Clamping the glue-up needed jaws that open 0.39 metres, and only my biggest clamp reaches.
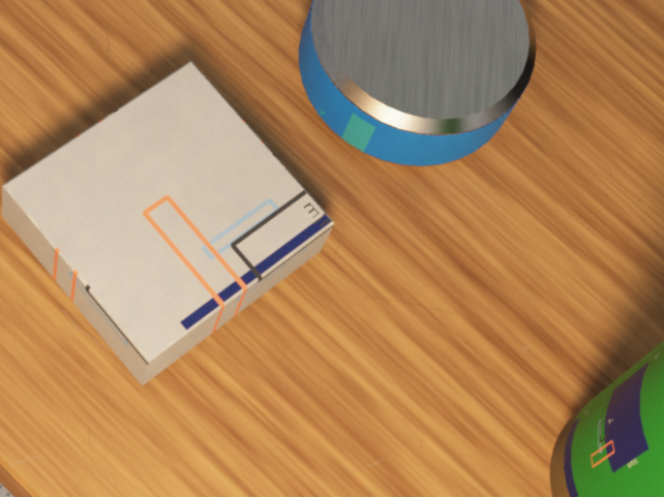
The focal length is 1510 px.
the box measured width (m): 0.085
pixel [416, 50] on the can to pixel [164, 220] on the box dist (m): 0.113
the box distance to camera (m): 0.509
